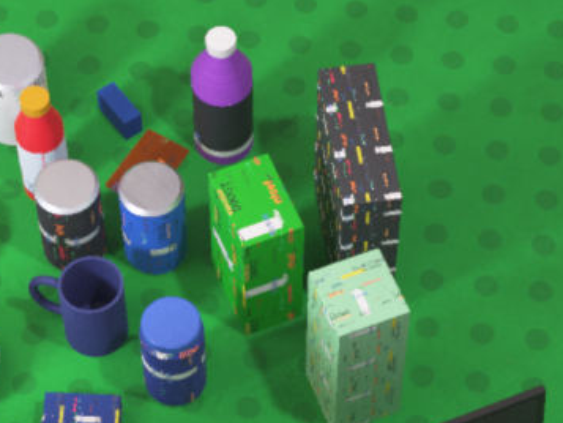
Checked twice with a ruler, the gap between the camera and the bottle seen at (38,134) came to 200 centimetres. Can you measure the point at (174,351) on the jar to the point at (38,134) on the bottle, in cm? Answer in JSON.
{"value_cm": 25}
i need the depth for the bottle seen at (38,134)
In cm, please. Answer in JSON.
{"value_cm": 200}
